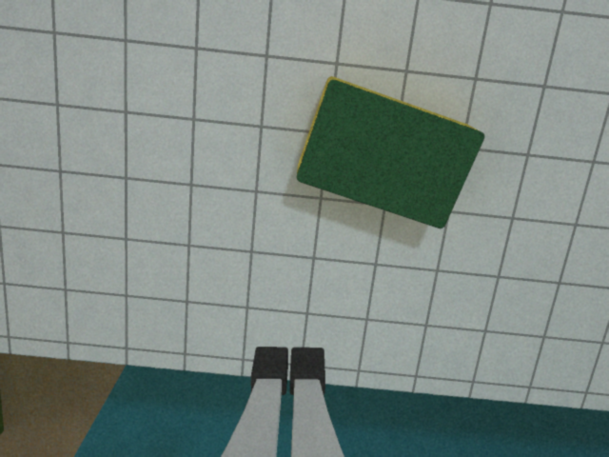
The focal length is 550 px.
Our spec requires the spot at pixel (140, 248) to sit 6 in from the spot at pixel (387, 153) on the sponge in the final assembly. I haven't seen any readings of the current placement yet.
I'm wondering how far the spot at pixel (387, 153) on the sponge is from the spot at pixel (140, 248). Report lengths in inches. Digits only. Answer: 8
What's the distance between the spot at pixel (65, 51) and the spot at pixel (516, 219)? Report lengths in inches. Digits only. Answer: 13
